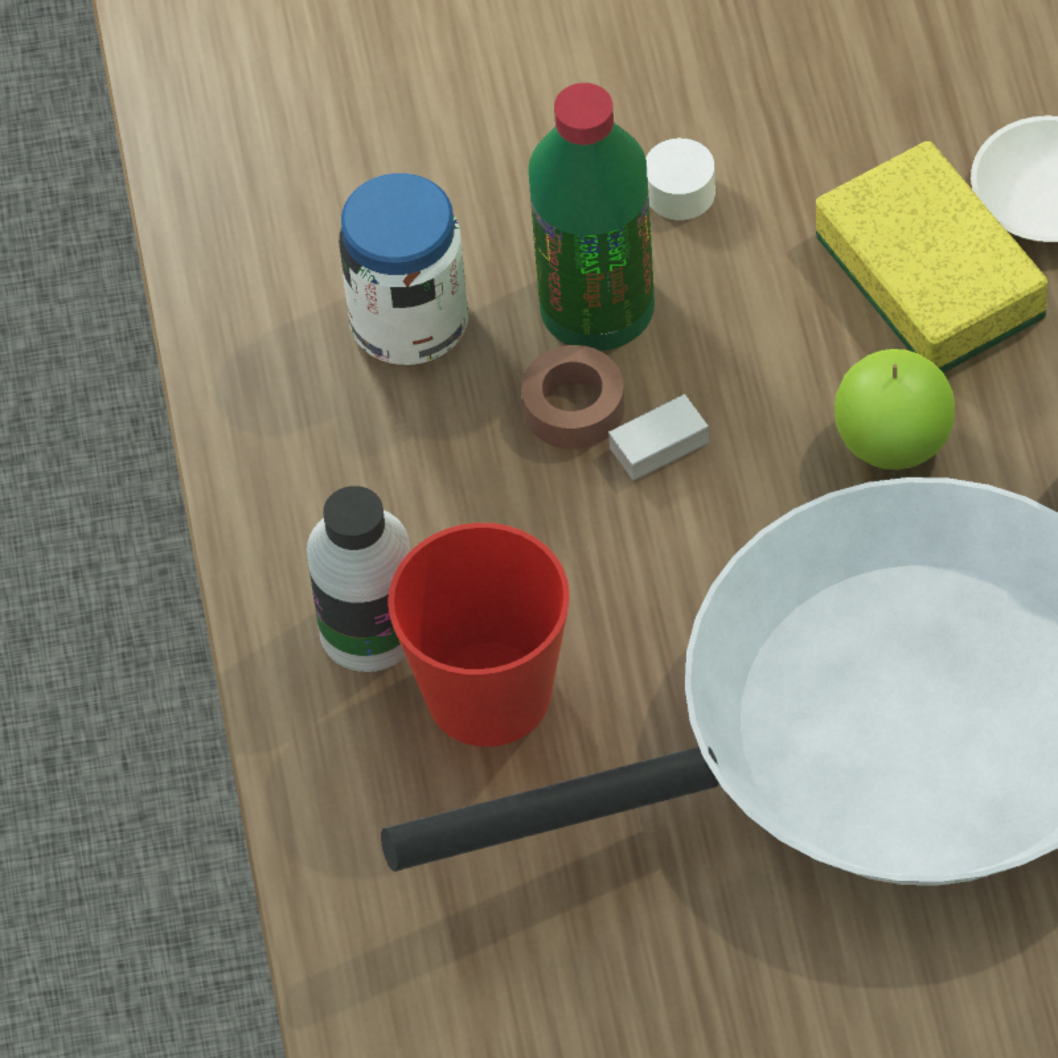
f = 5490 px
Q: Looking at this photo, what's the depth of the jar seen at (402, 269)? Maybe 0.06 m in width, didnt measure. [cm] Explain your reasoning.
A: True size ~ 6.2 cm
Edges: (344, 276), (462, 261)
Size in the image = sqrt((462 - 344)**2 + (276 - 261)**2) = 119 px
Depth = focal length * true size / size in the image = 5490 * 6.2 / 119 = 286.0 cm
